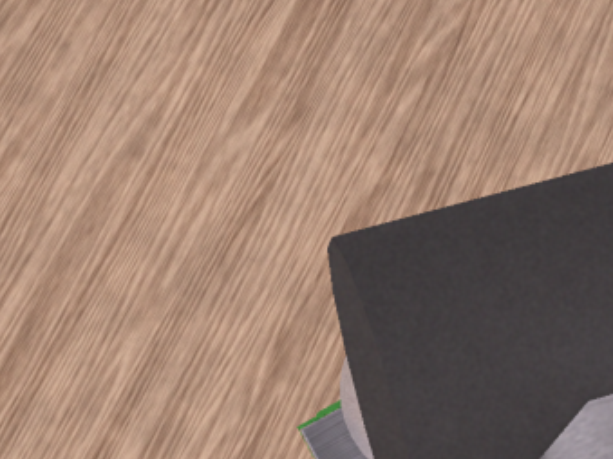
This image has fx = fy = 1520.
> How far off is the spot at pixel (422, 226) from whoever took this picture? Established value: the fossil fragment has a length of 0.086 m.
Around 0.301 m.
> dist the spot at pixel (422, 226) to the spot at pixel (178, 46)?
The distance is about 1.646 m.
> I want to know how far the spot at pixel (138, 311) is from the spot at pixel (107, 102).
Around 0.28 m, point to point.
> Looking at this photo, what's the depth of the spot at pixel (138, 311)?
Estimated at 1.793 m.
